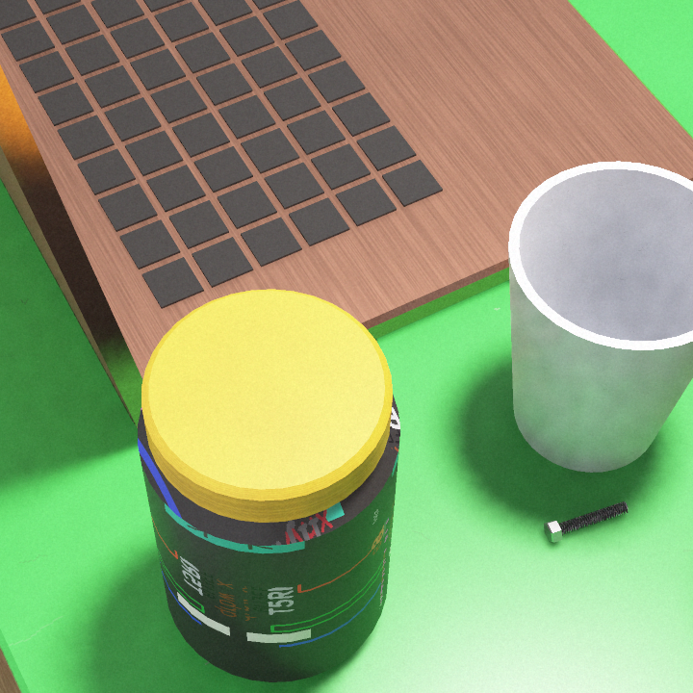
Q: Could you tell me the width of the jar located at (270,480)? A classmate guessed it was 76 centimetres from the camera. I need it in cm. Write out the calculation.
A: Distance ≈ 39.0 cm
Opposite edges: (150, 508), (397, 461)
Size in the image = sqrt((397 - 150)^2 + (508 - 461)^2) = 251 px
Focal length ≈ 1530 px
True size = distance * size in the image / focal length = 39.0 * 251 / 1530 = 6.4 cm
